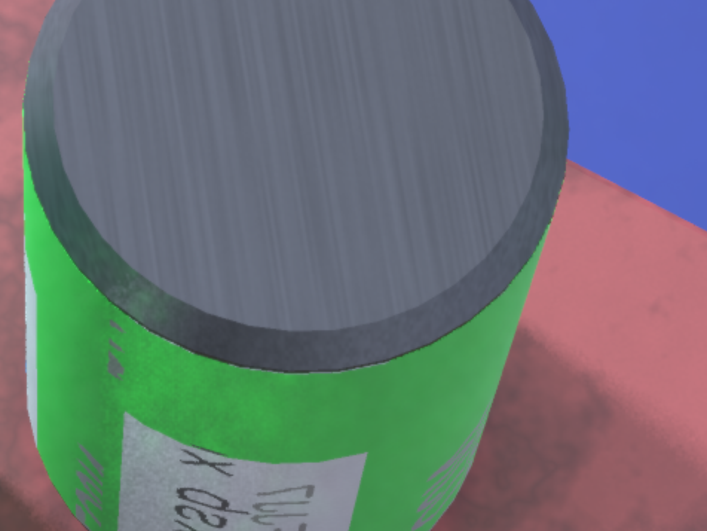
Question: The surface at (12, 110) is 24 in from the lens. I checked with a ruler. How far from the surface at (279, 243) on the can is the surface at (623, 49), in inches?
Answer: 41.7

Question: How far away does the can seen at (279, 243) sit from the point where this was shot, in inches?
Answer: 19

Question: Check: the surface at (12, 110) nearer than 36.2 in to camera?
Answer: yes

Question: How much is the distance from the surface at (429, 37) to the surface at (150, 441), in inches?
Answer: 2.9

